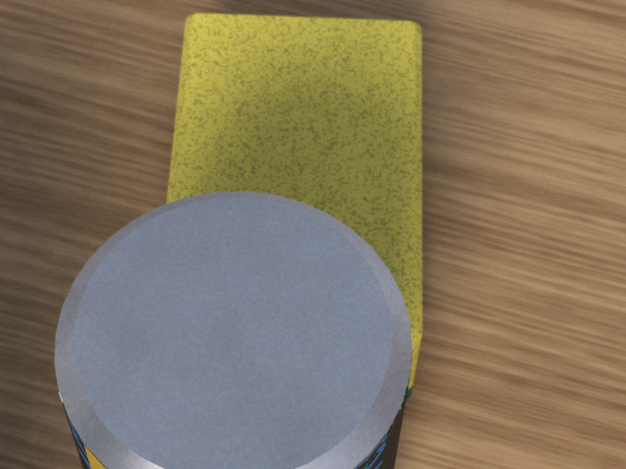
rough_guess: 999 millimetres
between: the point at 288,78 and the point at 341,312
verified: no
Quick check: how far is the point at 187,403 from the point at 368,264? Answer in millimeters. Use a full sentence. A string stretched from the point at 187,403 to the point at 368,264 would measure 43 millimetres.
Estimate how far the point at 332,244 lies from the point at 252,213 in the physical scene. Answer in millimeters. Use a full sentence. The straight-line distance between the point at 252,213 and the point at 332,244 is 17 millimetres.
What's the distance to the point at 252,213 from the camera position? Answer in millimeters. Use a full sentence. The camera is separated from the point at 252,213 by 276 millimetres.
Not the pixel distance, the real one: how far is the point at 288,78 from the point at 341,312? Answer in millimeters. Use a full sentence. Taking depth into account, the point at 288,78 and the point at 341,312 are 145 millimetres apart.
